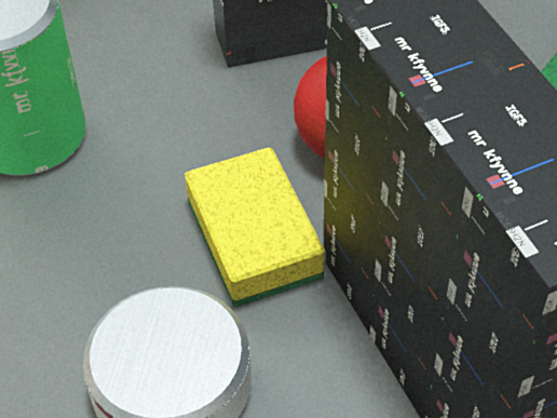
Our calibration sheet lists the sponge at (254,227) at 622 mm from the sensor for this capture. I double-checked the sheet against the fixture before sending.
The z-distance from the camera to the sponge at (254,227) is 622 mm.
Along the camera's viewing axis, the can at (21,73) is 616 mm out.
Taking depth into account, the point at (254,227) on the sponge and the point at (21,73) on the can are 156 mm apart.
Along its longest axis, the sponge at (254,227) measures 87 mm.
